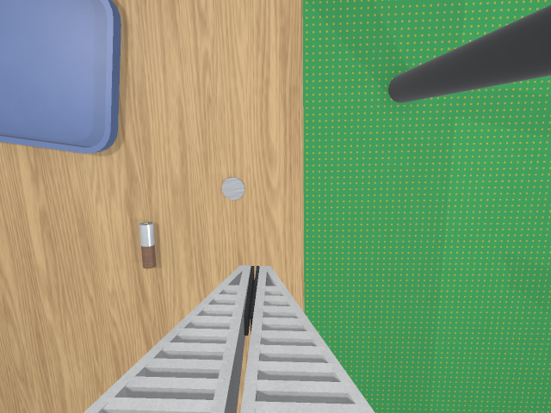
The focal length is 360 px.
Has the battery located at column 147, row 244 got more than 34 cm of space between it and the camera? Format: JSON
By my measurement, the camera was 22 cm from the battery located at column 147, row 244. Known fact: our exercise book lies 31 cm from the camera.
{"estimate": false}
